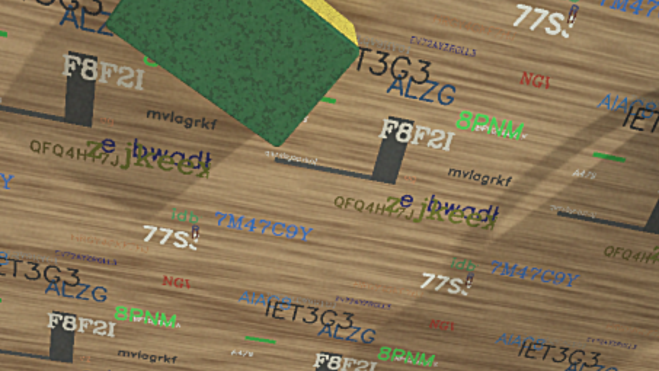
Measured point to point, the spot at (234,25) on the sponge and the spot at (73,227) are 16 cm apart.
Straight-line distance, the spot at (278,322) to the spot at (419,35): 18 cm.
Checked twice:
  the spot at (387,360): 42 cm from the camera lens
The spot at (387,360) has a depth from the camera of 42 cm.
